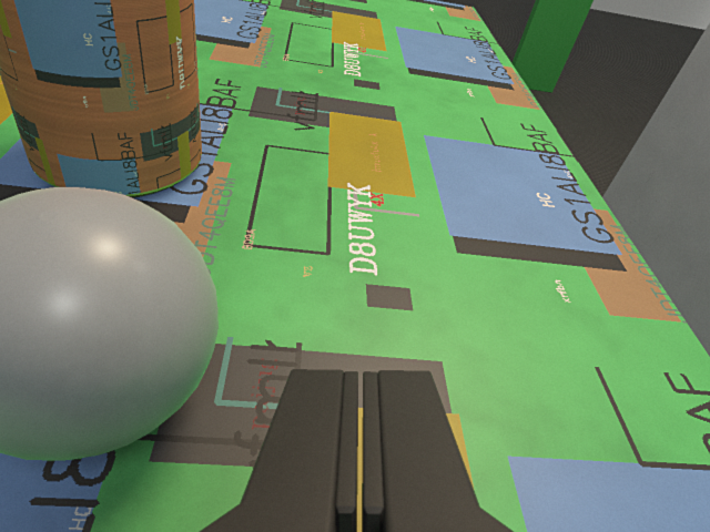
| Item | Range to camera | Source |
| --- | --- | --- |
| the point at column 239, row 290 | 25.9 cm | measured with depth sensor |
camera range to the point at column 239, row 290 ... 25.9 cm
